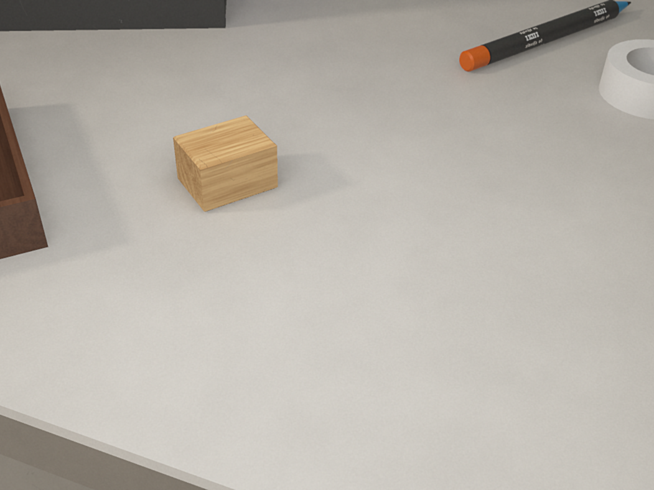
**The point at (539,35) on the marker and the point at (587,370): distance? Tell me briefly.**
Straight line: 24.3 cm.

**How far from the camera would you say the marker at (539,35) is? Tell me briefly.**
It's about 46.3 cm away.

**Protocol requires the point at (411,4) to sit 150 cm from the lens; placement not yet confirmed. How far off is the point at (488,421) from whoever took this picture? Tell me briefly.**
I'd estimate 26.7 cm.

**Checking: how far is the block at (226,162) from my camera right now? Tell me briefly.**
33.7 cm.

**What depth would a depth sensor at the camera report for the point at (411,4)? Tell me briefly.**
Depth: 51.4 cm.

